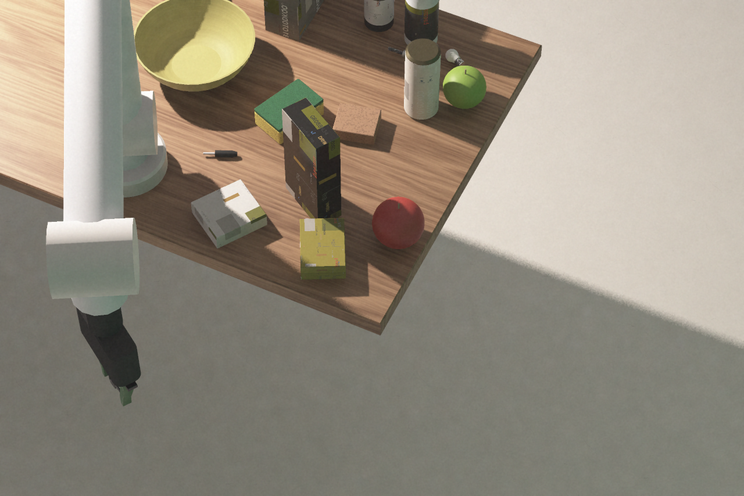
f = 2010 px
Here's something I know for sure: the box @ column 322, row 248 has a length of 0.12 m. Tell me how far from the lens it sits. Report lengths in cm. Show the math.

True size ≈ 12.0 cm, as given
Endpoints: (321, 218), (323, 279)
Size in pixels = √((323 − 321)² + (279 − 218)²) = 61 px
Depth = focal length × true size ÷ size in pixels = 2010 × 12.0 ÷ 61 = 395.4 cm
